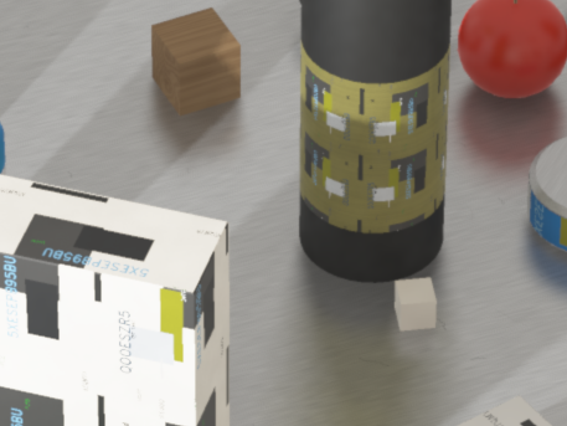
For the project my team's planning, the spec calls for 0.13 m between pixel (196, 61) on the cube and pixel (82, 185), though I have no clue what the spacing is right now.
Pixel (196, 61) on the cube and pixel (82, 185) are 0.11 m apart.
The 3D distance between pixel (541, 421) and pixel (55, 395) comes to 0.3 m.
